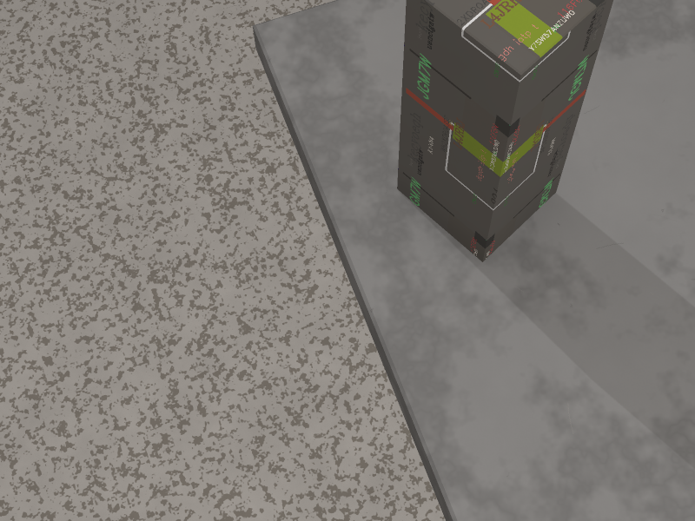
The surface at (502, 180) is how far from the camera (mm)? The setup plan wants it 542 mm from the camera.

636

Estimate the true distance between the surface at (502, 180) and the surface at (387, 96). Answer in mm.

164

